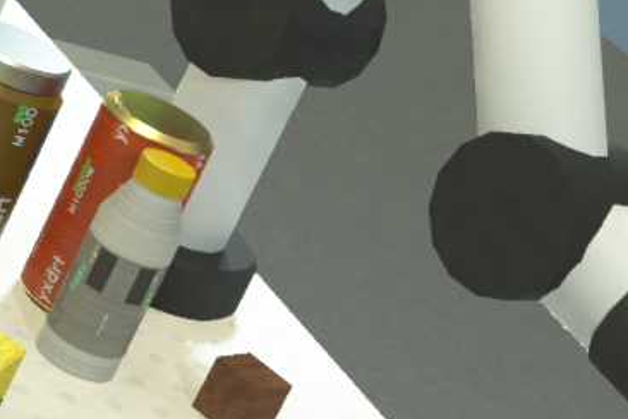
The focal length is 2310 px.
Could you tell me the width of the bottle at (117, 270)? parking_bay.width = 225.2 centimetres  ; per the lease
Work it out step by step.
Depth ≈ 119.7 cm
Opposite edges: (80, 244), (158, 283)
Apparent size = √((158 − 80)² + (283 − 244)²) = 87 px
Actual size = depth × apparent size / focal length = 119.7 × 87 / 2310 = 4.5 cm
